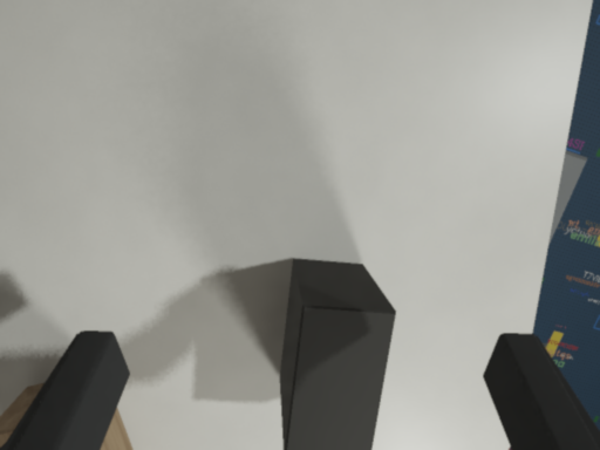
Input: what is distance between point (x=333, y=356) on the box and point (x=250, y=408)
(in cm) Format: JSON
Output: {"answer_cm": 9.6}
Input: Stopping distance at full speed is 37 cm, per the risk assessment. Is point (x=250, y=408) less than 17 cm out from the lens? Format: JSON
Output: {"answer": false}
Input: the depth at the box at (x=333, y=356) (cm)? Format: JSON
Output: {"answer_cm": 16.3}
